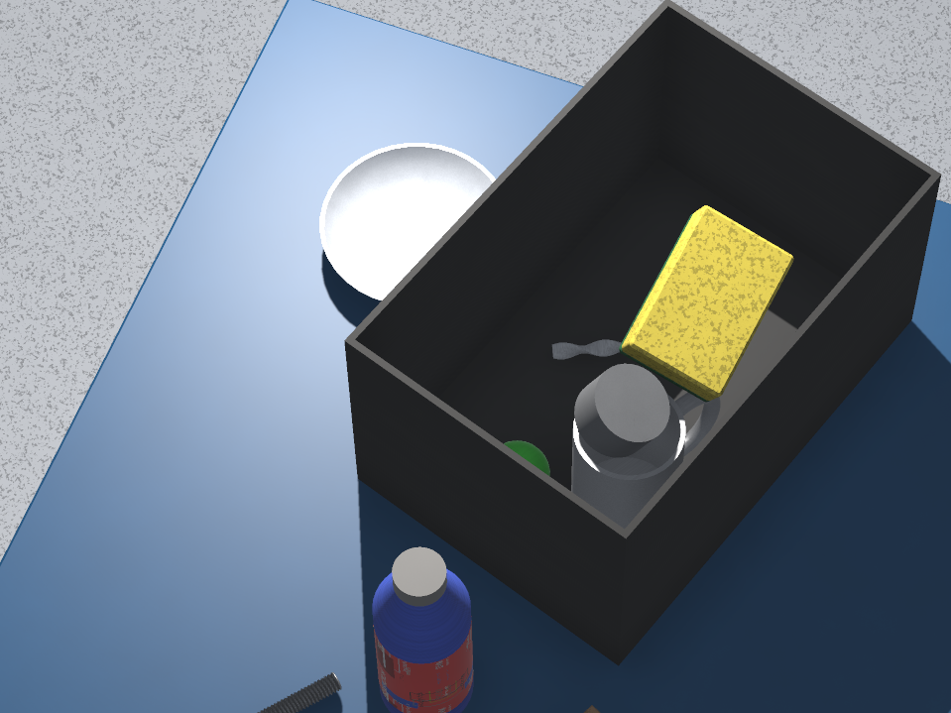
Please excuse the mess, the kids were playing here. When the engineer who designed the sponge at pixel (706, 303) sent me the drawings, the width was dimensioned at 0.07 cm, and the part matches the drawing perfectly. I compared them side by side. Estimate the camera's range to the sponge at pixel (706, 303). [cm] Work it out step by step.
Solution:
0.07 cm can't be right, so I'll go by the picture.
Actual size ~ 6.5 cm
Opposite edges: (658, 277), (756, 331)
Apparent size = sqrt((756 - 658)**2 + (331 - 277)**2) = 112 px
Focal length ~ 3350 px
Depth = focal length * actual size / apparent size = 3350 * 6.5 / 112 = 194.4 cm
